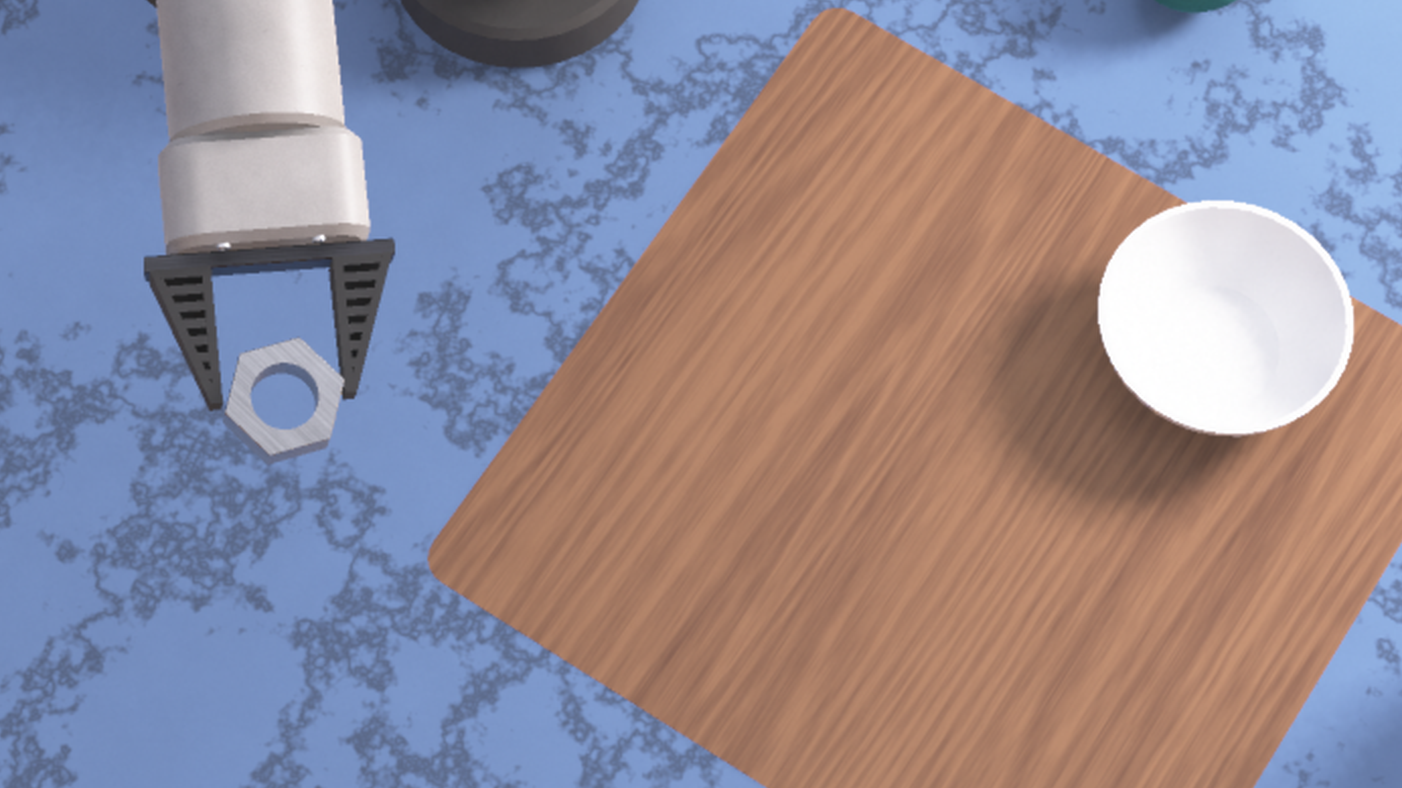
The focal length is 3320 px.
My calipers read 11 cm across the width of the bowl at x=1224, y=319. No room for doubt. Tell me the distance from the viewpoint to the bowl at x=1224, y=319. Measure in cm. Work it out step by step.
Physical span ≈ 11.0 cm (from the question)
Opposite edges: (1101, 318), (1352, 318)
Apparent span = 1352 − 1101 = 251 px
Distance from the camera = focal length × physical span ÷ apparent span = 3320 × 11.0 ÷ 251 = 145.5 cm
